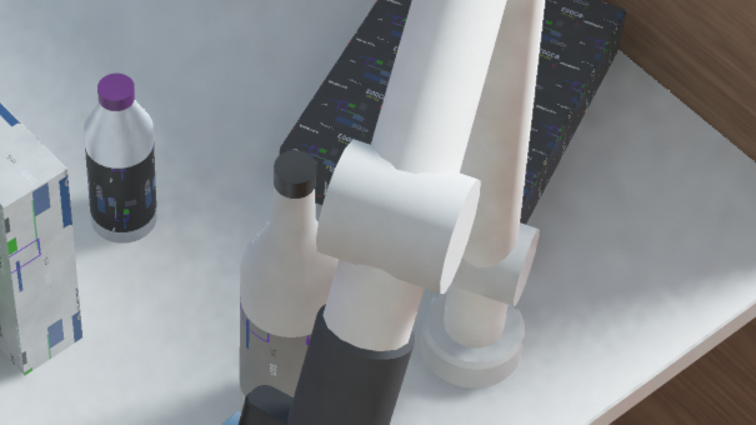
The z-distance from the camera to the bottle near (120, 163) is 5.4 ft.
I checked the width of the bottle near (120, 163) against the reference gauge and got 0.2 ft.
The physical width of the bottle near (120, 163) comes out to 0.2 ft.
